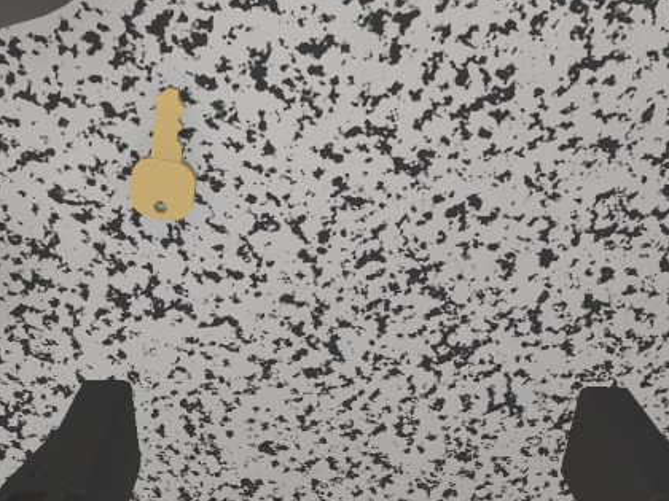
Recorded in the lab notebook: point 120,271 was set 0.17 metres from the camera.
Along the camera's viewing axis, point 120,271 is 0.17 metres out.
